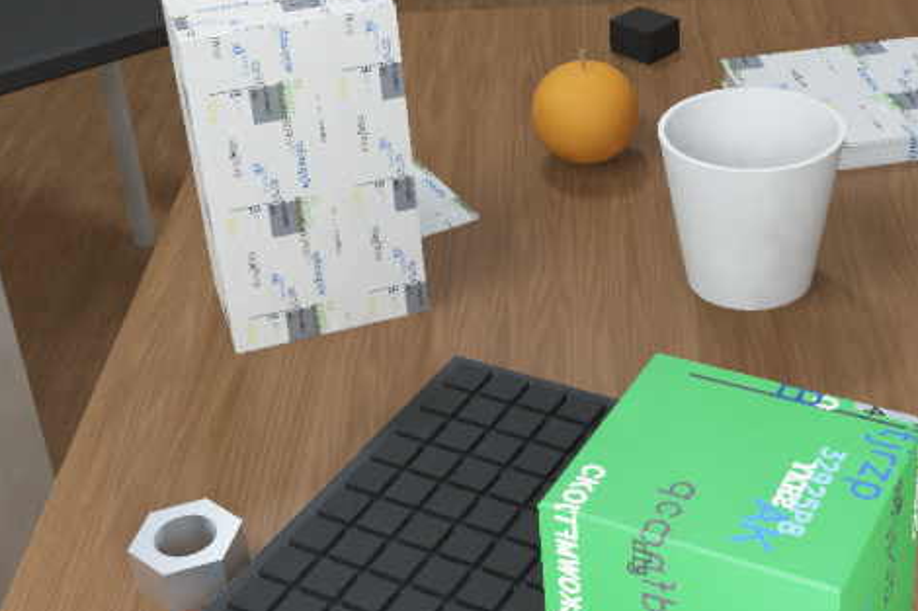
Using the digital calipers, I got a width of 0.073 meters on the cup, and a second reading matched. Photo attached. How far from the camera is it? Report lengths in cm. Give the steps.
Actual span ≈ 7.3 cm (as stated)
Opposite edges: (672, 199), (829, 199)
Span in the image = 829 − 672 = 157 px
Focal length ≈ 1600 px
Depth = focal length × actual span ÷ span in the image = 1600 × 7.3 ÷ 157 = 74.4 cm
